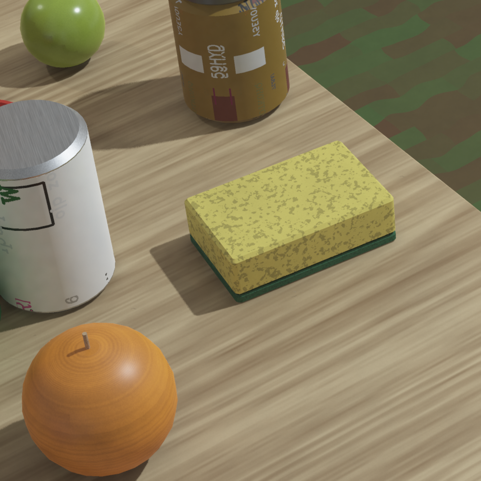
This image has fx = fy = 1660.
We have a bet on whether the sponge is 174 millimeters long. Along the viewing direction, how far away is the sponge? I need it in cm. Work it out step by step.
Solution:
Actual span ≈ 11.7 cm
Opposite edges: (201, 255), (379, 183)
Span in pixels = √((379 - 201)² + (255 - 183)²) = 192 px
Distance = focal length × actual span / span in pixels = 1660 × 11.7 / 192 = 101.2 cm
